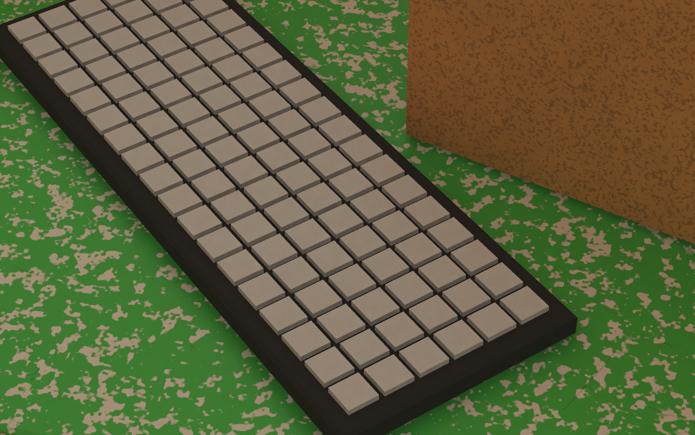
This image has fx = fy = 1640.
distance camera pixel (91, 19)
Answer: I'd say 920 mm.
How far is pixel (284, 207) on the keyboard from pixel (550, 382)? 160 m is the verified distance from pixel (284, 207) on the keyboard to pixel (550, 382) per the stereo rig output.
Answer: Roughly 158 mm. The 160 m figure must have the wrong number or unit.
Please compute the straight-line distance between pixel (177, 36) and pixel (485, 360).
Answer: They're about 289 mm apart.
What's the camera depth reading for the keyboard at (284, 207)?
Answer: About 804 mm.
